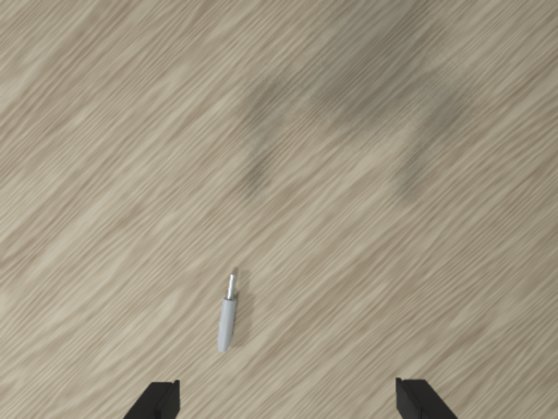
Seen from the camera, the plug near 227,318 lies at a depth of 25.4 centimeters.
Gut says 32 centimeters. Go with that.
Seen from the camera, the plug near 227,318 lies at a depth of 25.4 centimeters.
